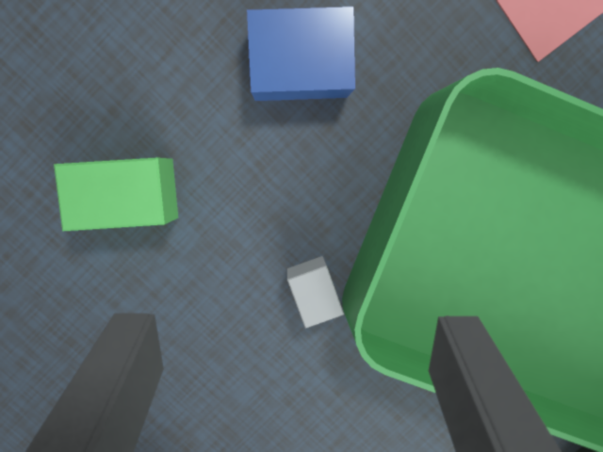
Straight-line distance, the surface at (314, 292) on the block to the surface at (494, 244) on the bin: 144 millimeters.
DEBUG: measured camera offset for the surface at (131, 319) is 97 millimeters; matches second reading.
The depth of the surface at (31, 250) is 341 millimeters.
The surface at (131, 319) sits 97 millimeters from the camera.
